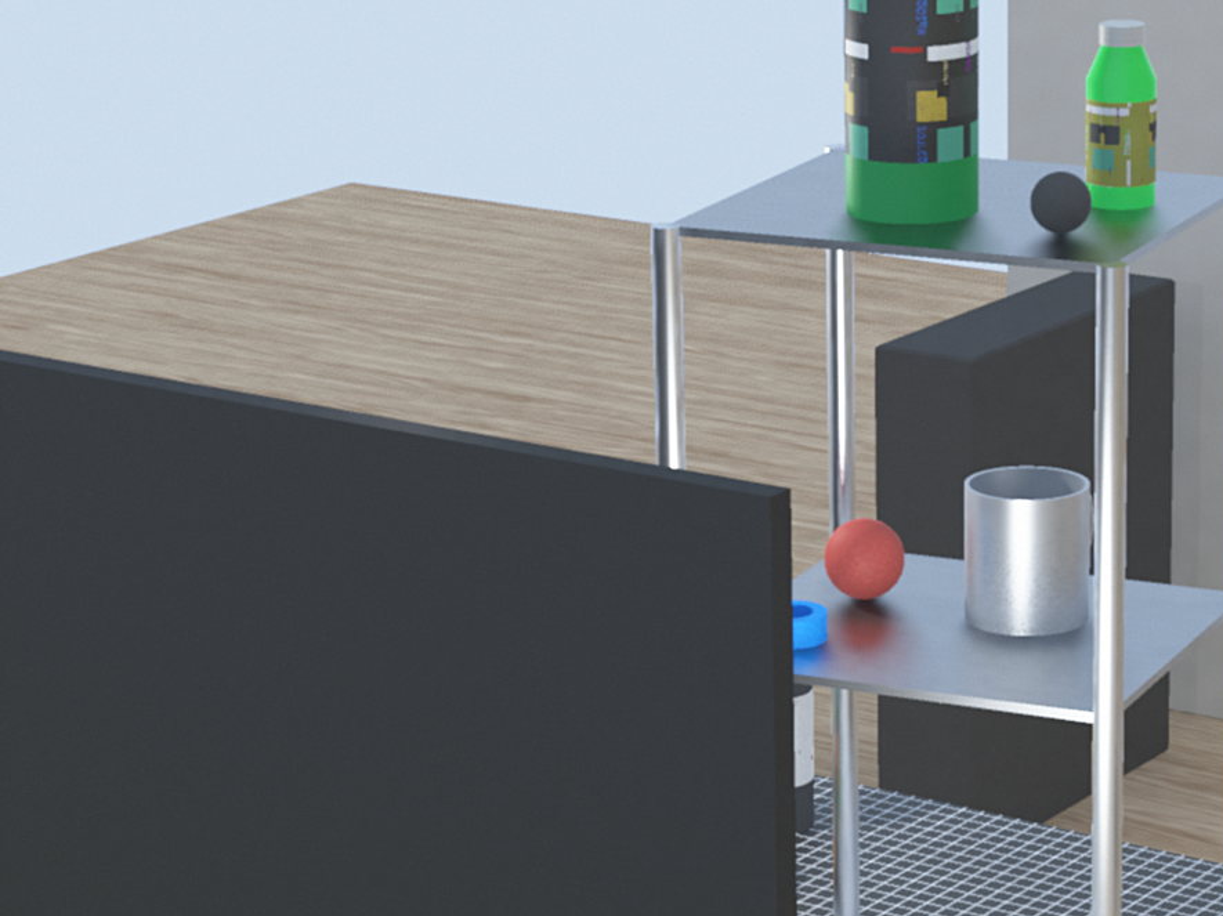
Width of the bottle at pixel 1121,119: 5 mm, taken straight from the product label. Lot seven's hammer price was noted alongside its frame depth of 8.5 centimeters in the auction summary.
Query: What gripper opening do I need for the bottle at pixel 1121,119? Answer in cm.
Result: I think there's been a mix-up: it looks like 5 centimeters, not 5 mm.
